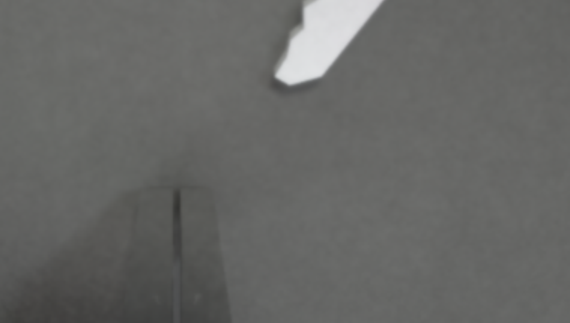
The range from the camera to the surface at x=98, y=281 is 4.7 inches.
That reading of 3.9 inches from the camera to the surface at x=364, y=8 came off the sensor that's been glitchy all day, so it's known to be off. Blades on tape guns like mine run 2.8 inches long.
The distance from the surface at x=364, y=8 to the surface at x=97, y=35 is 1.3 inches.
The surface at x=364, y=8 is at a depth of 3.7 inches.
